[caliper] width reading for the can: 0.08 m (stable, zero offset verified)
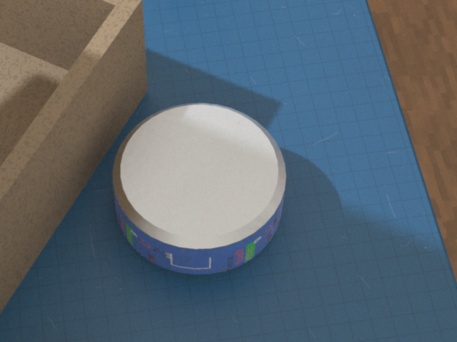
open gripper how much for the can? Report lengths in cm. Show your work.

Real size = 8.0 cm (given)
So the width is 8.0 cm.
